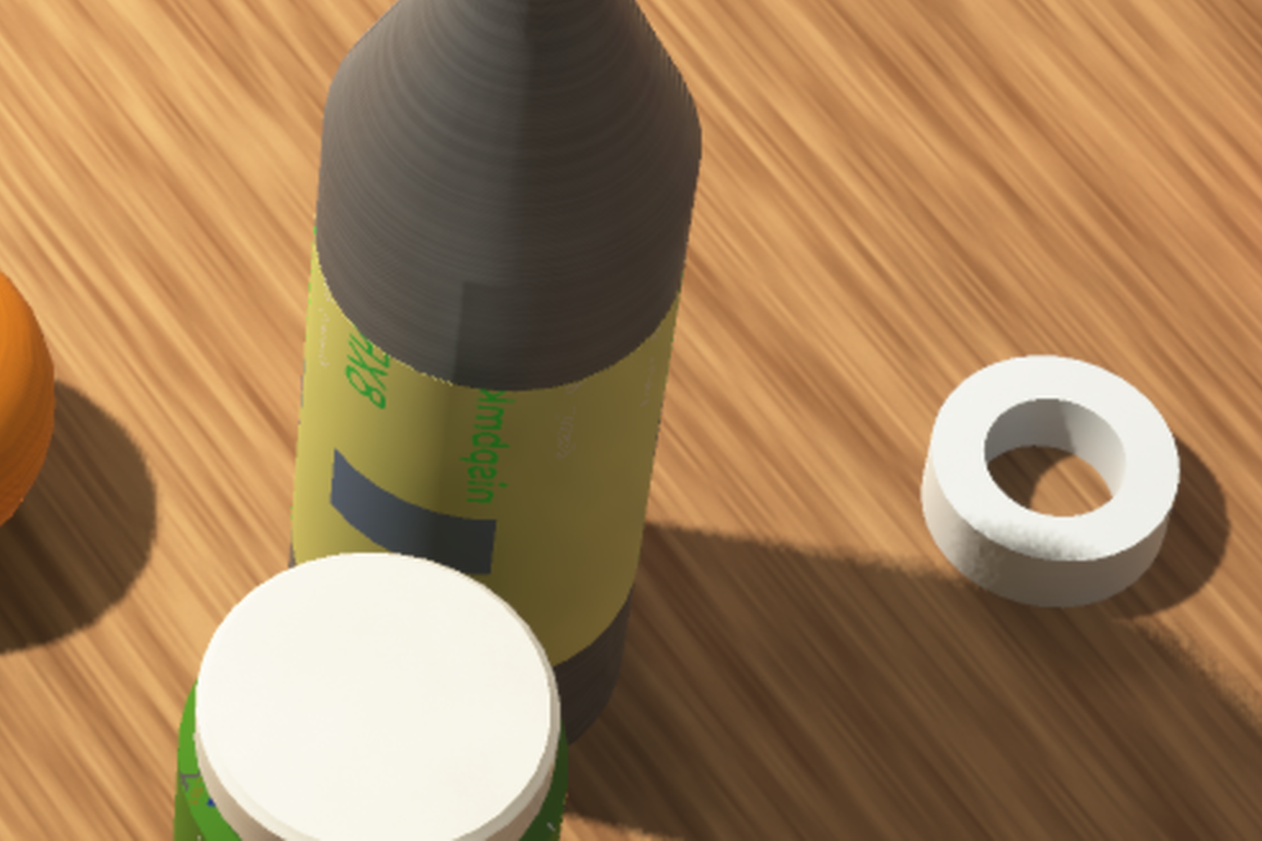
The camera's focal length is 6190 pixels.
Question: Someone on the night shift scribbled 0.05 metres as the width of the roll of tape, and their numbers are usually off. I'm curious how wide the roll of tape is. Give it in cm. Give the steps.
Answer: Depth ≈ 138.8 cm
Edge pixels: (928, 448), (1169, 514)
Apparent size = √((1169 − 928)² + (514 − 448)²) = 250 px
Real size = depth × apparent size / focal length = 138.8 × 250 / 6190 = 5.6 cm
